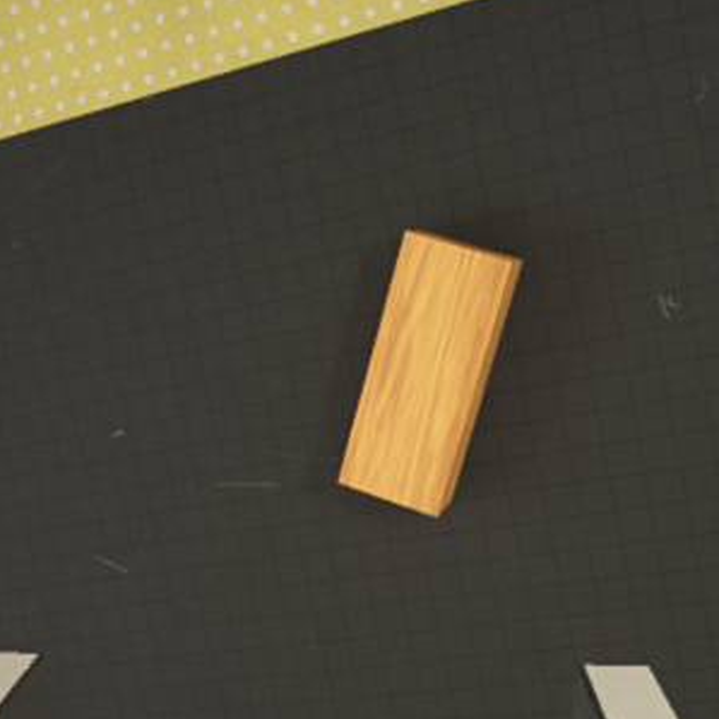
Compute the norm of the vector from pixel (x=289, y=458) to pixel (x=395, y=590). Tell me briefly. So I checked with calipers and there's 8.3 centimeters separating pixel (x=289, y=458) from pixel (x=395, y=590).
Pixel (x=289, y=458) and pixel (x=395, y=590) are 8.3 centimeters apart.

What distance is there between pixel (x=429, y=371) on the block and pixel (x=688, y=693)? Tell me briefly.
A string stretched from pixel (x=429, y=371) on the block to pixel (x=688, y=693) would measure 19.1 centimeters.

